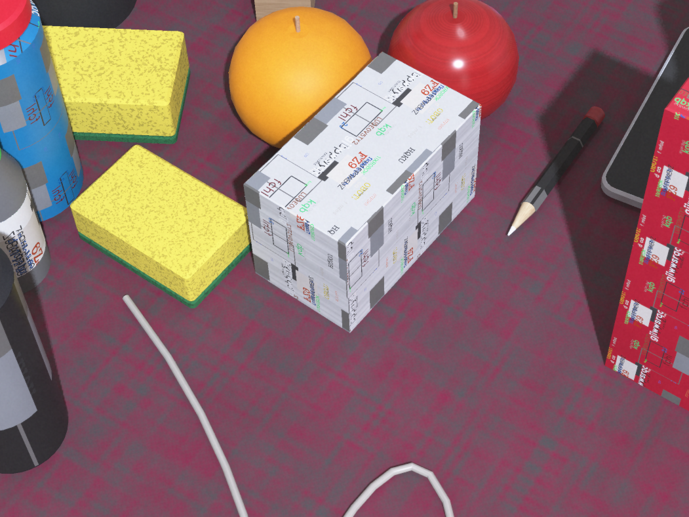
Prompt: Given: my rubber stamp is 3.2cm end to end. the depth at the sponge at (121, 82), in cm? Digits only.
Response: 80.3

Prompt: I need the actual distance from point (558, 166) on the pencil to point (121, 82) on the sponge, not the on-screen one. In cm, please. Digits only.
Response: 25.7

